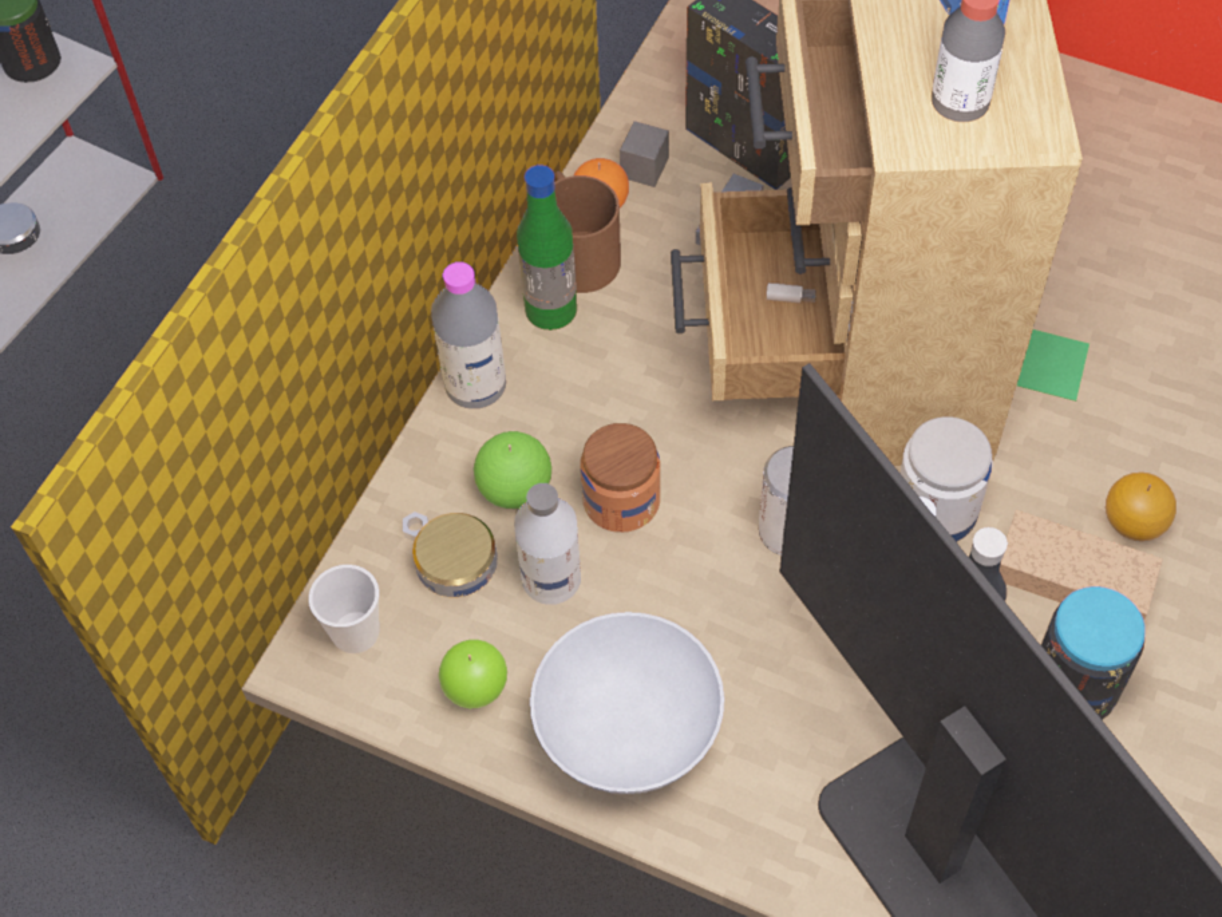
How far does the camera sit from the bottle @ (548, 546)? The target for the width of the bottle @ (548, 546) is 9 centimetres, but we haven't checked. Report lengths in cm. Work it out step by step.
Physical size ≈ 5.9 cm
Opposite edges: (517, 546), (577, 540)
Size in pixels = sqrt((577 - 517)^2 + (546 - 540)^2) = 60 px
Focal length ≈ 1820 px
Distance = focal length * physical size / size in pixels = 1820 * 5.9 / 60 = 179.0 cm
